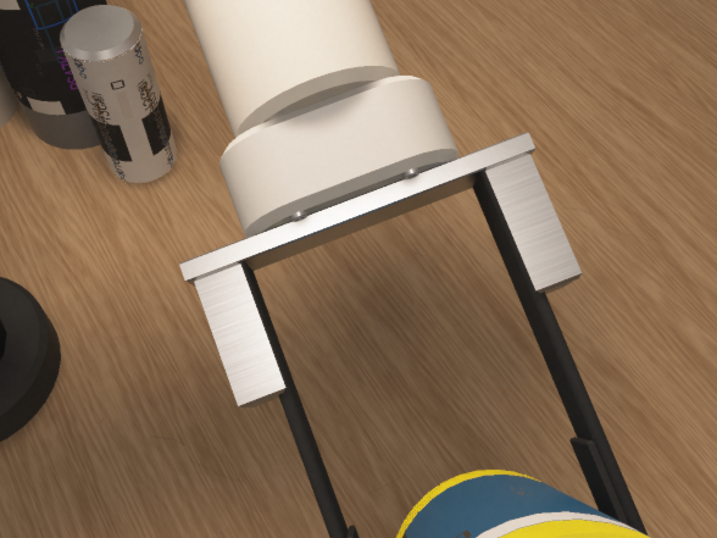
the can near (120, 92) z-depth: 55.2 cm
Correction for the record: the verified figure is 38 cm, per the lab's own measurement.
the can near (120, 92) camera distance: 38 cm
